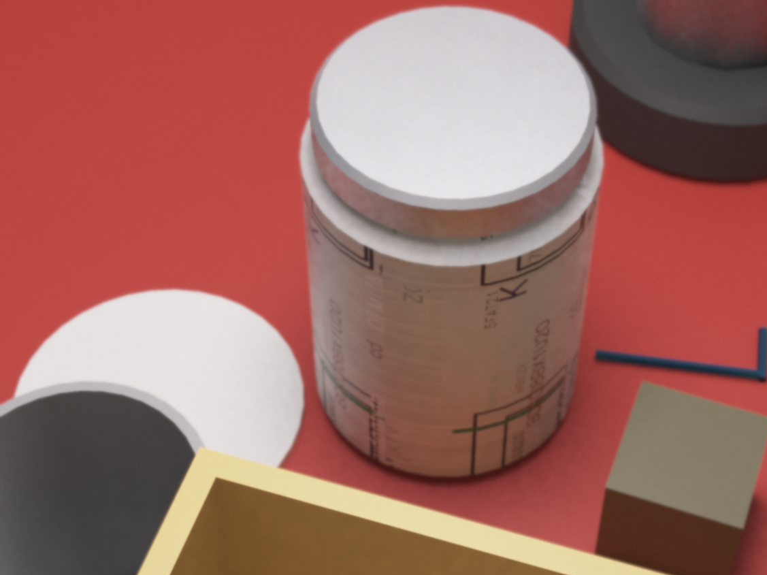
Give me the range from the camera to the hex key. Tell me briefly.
54 centimetres.
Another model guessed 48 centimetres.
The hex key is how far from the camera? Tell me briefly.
54 centimetres.
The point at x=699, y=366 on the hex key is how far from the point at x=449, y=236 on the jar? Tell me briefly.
~14.3 centimetres
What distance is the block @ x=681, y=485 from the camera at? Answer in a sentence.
It's about 46.9 centimetres away.
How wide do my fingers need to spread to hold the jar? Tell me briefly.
Around 8 centimetres across.
